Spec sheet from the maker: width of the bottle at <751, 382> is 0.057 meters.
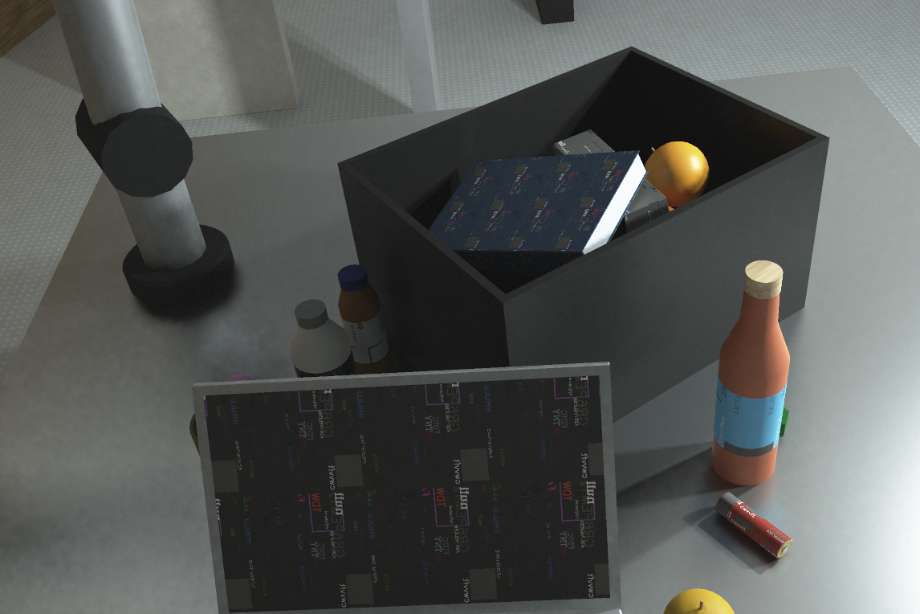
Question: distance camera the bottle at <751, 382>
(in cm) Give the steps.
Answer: Actual size ~ 5.7 cm (from the question)
Opposite edges: (719, 369), (787, 375)
Size in pixels = sqrt((787 - 719)**2 + (375 - 369)**2) = 68 px
Focal length ~ 960 px
Depth = focal length * actual size / size in pixels = 960 * 5.7 / 68 = 80.5 cm
